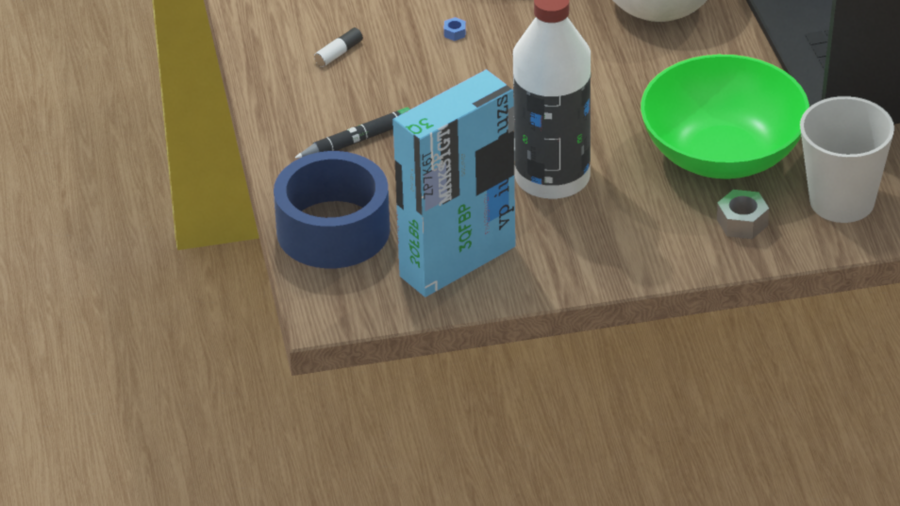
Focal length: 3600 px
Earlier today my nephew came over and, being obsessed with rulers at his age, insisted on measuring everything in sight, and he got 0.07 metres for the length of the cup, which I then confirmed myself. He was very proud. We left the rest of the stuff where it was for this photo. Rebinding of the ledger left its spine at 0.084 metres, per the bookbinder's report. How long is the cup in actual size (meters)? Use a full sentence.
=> Along its longest axis, the cup measures 0.07 metres.
